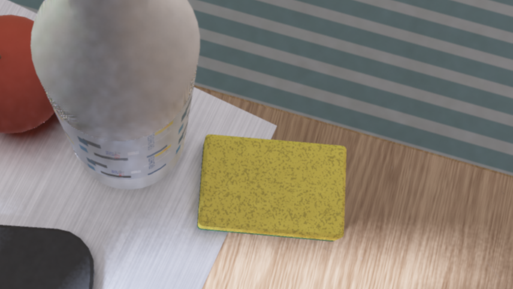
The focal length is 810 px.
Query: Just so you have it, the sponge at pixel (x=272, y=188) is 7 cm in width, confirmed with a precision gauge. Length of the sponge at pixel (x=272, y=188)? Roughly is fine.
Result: It's 10 cm long.
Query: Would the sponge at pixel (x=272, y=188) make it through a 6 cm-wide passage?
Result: no
